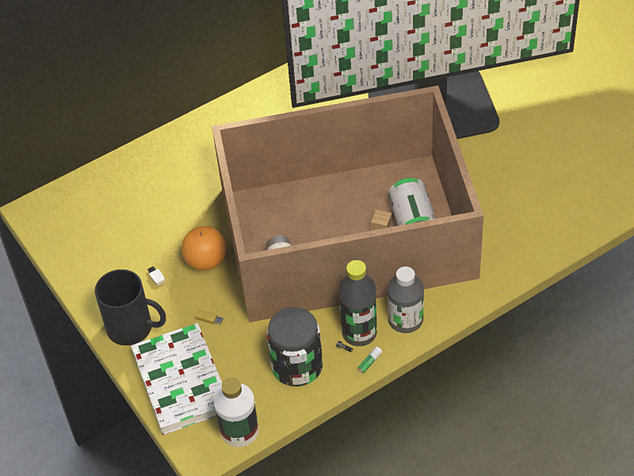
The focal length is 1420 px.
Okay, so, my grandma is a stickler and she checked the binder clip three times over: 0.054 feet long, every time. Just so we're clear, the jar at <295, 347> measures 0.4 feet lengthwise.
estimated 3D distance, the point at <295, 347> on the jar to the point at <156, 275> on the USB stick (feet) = 1.1
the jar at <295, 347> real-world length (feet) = 0.4
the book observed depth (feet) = 6.9
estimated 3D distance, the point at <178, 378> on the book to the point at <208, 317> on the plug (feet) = 0.4
